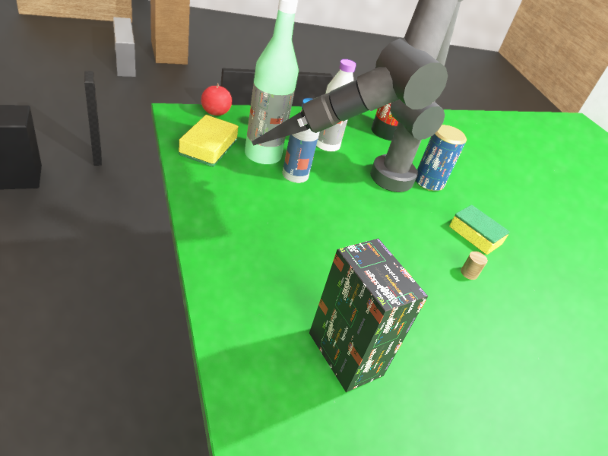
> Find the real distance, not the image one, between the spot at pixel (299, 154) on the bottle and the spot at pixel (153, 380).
94.7 centimeters
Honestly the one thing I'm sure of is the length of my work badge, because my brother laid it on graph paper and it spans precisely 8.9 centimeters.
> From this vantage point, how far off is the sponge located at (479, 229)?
87.6 centimeters
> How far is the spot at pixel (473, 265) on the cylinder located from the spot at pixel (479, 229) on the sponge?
10.2 centimeters
